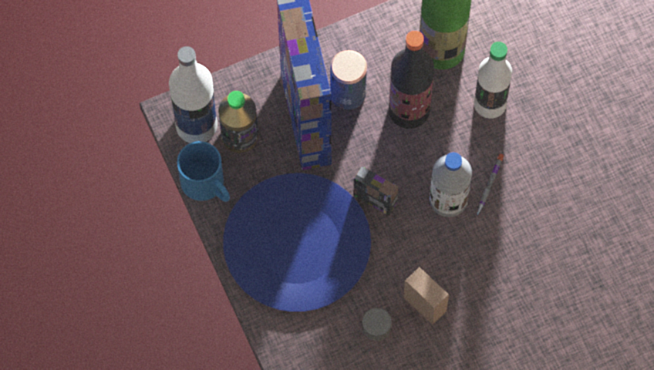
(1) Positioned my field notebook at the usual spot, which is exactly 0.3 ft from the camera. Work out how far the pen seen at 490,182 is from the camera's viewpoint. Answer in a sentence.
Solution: Measured from the camera, the pen seen at 490,182 is 13.2 ft away.
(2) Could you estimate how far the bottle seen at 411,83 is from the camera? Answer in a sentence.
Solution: The bottle seen at 411,83 is at a depth of 12.8 ft.
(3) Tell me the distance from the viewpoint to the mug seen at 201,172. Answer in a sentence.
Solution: The range from the camera to the mug seen at 201,172 is 13.3 ft.
